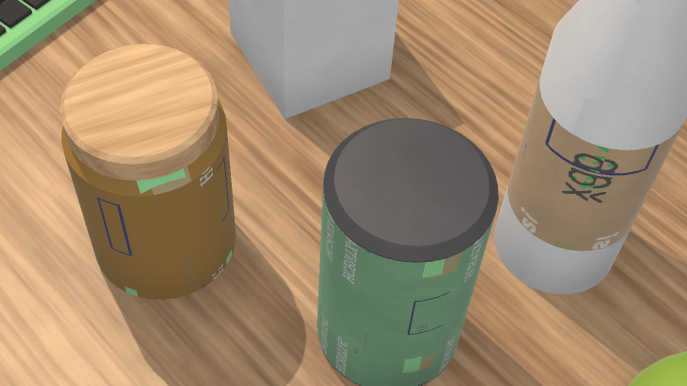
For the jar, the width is 2.6 in.
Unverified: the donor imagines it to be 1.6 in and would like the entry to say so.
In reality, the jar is 2.6 in wide.
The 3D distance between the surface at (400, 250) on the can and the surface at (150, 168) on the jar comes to 4.2 in.
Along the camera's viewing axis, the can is 14.3 in out.
